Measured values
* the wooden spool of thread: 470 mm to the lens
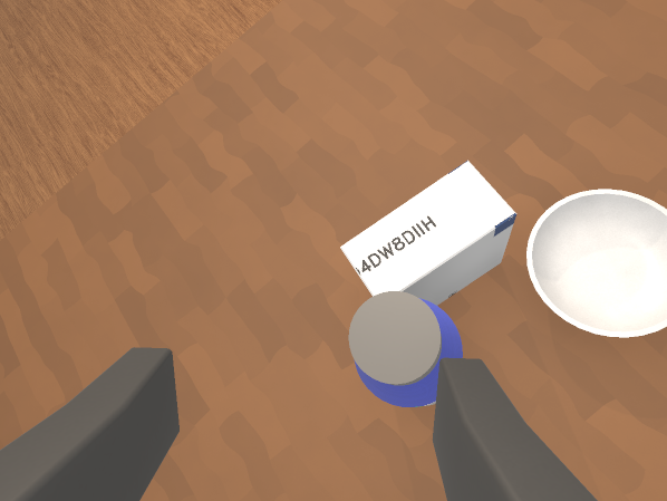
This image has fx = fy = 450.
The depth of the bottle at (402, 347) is 143 mm.
